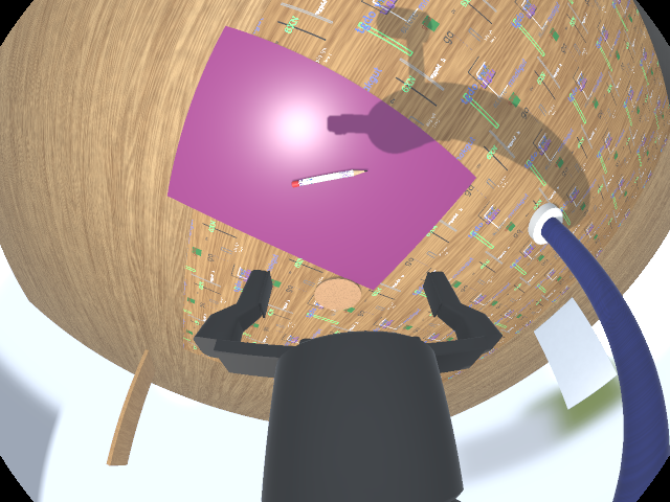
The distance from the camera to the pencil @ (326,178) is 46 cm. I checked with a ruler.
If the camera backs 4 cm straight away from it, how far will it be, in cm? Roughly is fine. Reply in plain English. Going by the figure you gave, it's 50 cm.
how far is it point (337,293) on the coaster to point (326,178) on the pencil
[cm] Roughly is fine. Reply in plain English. Straight line: 33 cm.
